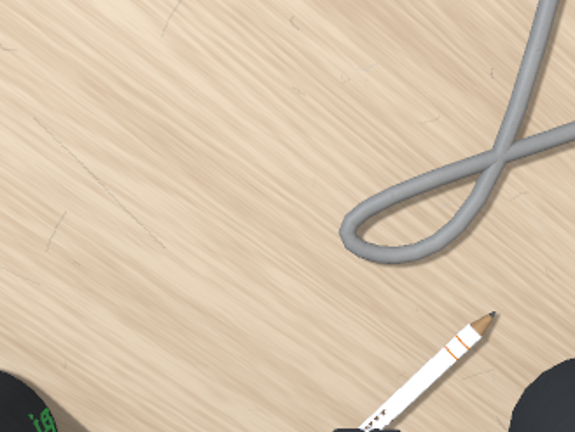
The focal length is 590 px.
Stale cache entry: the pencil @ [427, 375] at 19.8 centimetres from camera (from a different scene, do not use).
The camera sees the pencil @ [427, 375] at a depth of 23.4 centimetres.
